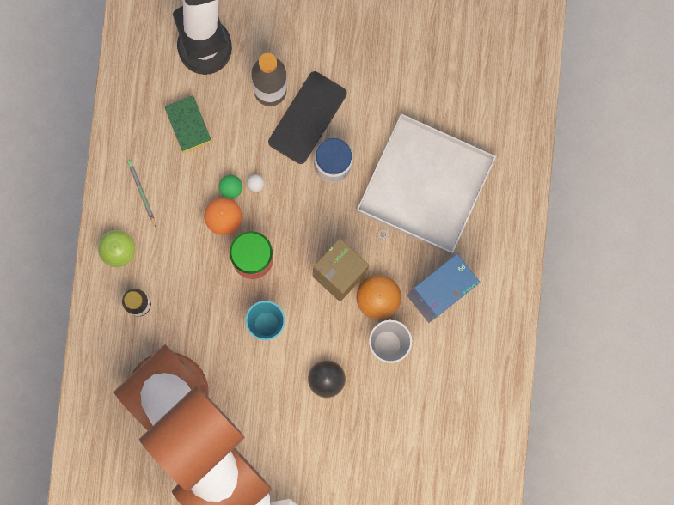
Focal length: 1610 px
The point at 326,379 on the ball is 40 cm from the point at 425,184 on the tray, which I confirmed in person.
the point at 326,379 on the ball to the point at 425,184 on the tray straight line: 40 cm.
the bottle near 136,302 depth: 277 cm.
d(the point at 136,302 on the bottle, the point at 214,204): 22 cm.
